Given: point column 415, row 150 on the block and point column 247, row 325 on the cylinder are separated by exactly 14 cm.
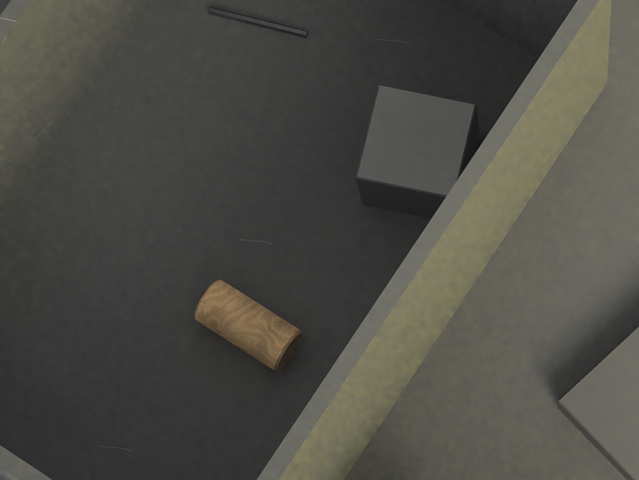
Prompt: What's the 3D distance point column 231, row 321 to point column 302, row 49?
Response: I get 18 cm.

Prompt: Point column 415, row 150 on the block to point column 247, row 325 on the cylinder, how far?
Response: I get 14 cm.

